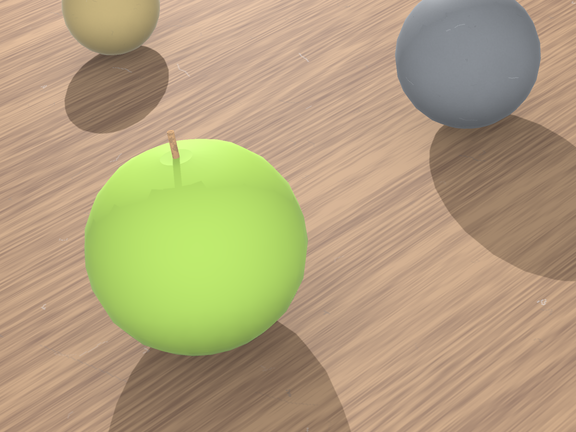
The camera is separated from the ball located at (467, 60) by 53.2 centimetres.
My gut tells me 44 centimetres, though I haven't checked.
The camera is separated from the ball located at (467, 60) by 53.2 centimetres.
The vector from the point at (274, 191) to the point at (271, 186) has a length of 0.2 centimetres.
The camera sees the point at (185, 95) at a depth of 65.6 centimetres.
